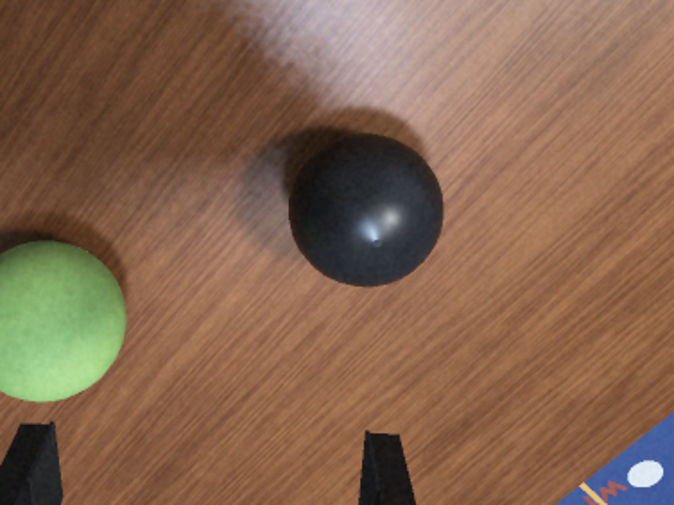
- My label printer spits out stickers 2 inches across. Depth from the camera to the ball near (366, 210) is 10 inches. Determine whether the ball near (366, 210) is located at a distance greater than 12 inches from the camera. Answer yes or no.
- No.
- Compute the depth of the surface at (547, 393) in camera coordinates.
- Measured from the camera, the surface at (547, 393) is 15 inches away.
